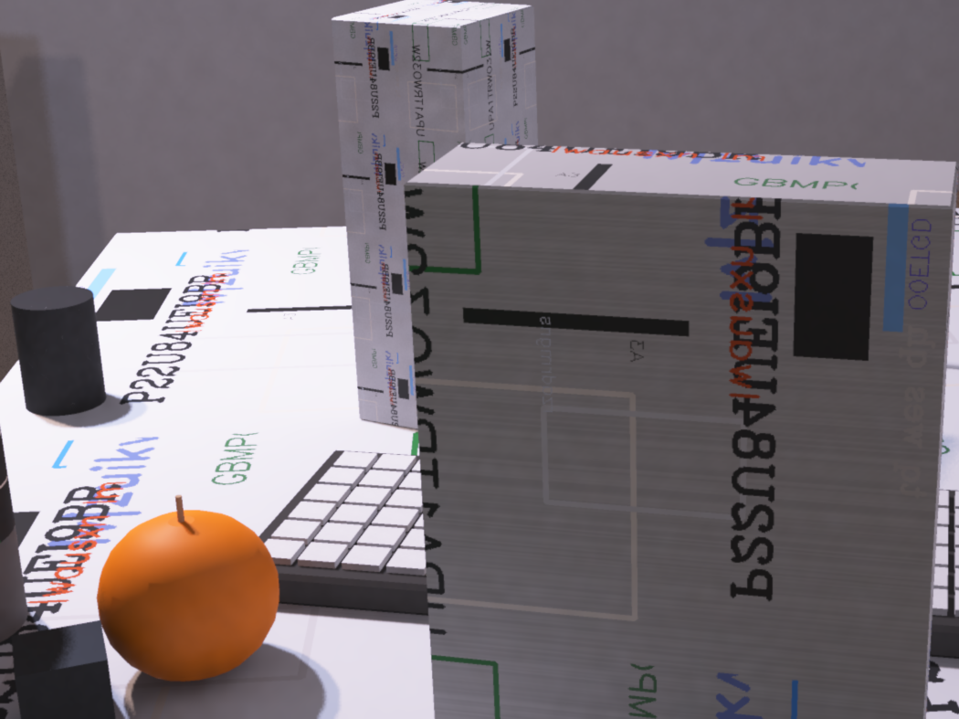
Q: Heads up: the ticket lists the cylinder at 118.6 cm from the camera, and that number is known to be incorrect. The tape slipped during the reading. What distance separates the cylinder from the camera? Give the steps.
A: Physical size ≈ 6.8 cm
Edge pixels: (50, 287), (68, 414)
Size in the image = √((68 − 50)² + (414 − 287)²) = 128 px
Focal length ≈ 1660 px
Depth = focal length × physical size / size in the image = 1660 × 6.8 / 128 = 88.2 cm
